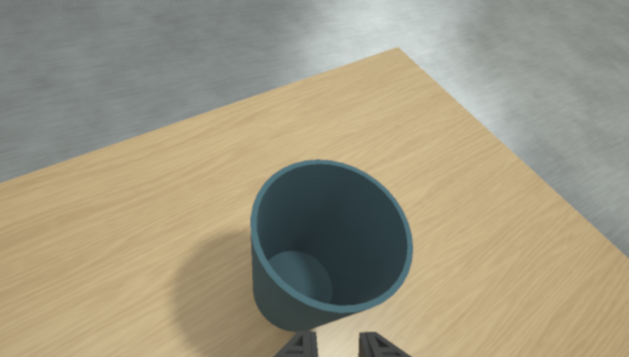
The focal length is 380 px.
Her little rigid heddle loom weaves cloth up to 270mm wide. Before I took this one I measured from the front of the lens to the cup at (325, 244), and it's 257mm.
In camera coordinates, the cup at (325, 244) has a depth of 257mm.
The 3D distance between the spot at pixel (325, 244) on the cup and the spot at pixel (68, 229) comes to 171mm.
